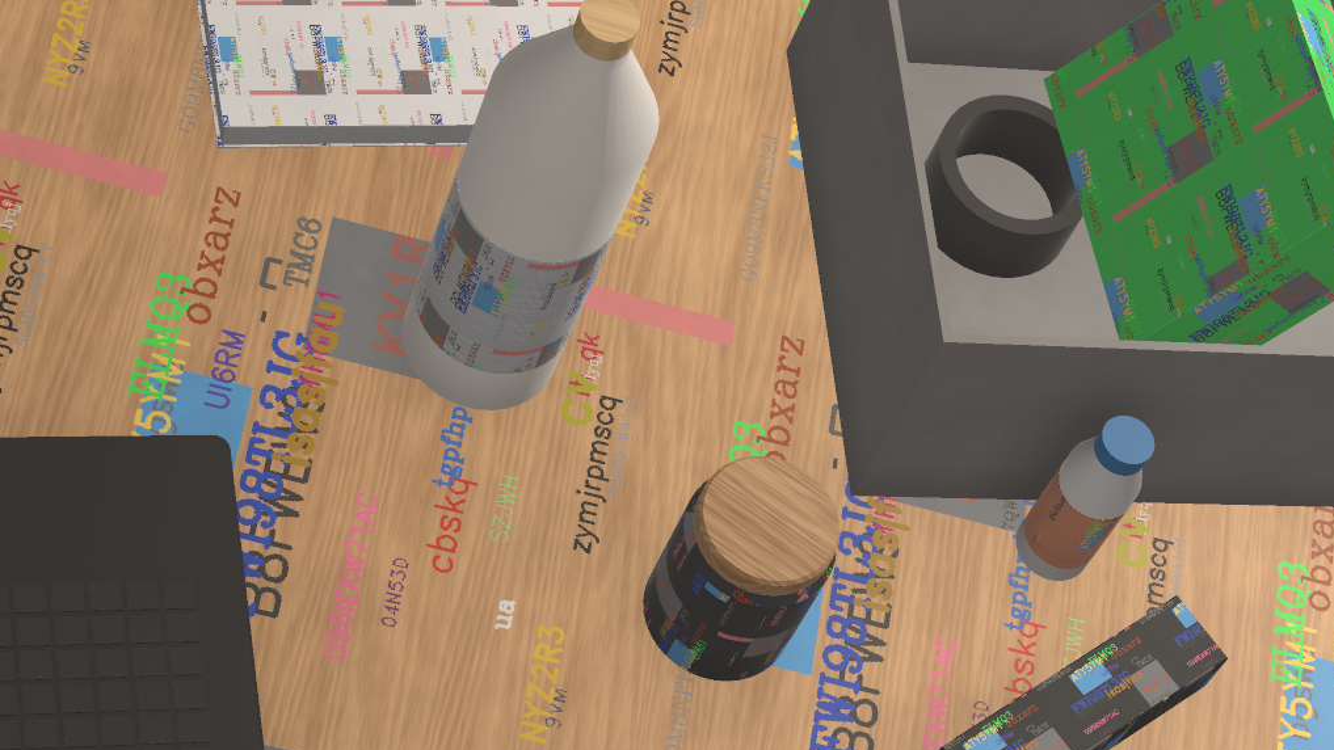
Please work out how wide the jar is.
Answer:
0.08 m.
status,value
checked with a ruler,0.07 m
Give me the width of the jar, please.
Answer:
0.07 m.
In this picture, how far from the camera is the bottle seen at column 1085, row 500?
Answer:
1.81 m.
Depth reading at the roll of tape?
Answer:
1.92 m.
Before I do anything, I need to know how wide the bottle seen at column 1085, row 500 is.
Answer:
0.04 m.
